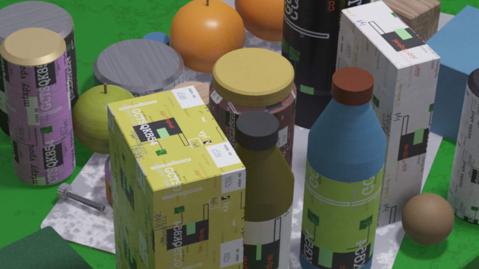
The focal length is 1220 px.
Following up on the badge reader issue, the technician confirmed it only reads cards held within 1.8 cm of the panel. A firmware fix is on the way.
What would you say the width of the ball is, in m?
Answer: About 0.042 metres.
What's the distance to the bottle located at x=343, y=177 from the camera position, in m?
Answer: About 0.891 metres.
